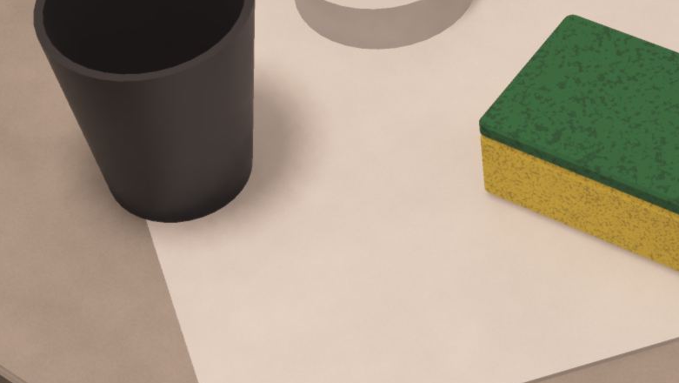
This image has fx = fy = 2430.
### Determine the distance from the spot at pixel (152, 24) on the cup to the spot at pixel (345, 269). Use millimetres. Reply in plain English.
Looks like 105 mm.

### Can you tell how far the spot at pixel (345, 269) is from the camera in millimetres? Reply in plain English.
Maybe 771 mm.

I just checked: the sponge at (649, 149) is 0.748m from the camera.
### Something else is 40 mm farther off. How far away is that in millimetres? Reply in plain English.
It works out to 788 mm.

